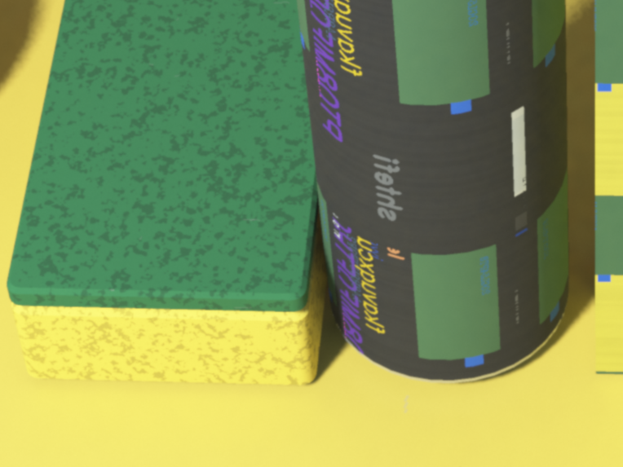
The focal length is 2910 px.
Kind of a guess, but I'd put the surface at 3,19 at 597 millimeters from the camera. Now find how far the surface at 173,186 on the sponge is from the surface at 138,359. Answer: 38 millimeters.
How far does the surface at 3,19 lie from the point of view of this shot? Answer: 717 millimeters.
